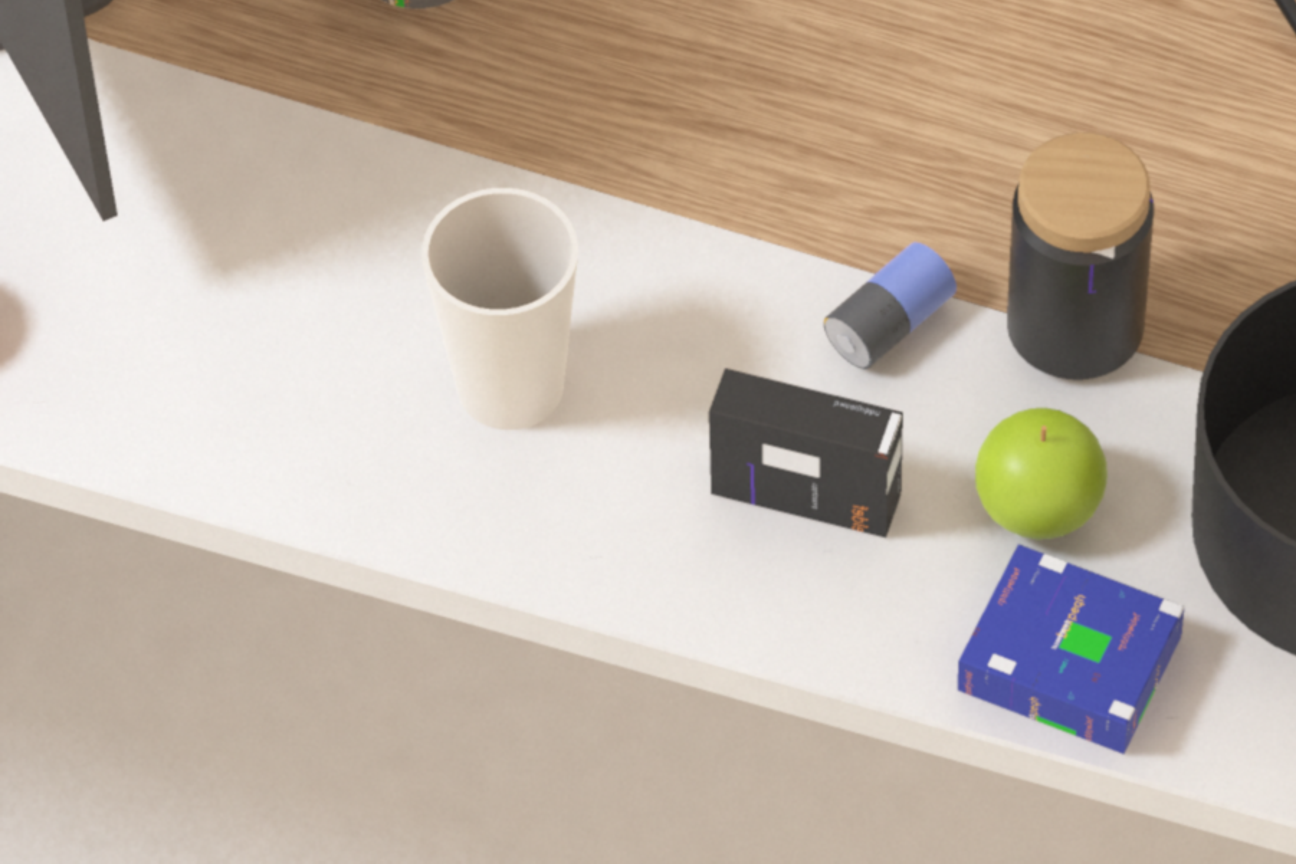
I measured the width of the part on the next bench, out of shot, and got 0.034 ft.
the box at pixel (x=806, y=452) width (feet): 0.3
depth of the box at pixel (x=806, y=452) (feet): 8.8
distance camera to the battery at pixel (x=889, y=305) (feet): 9.1
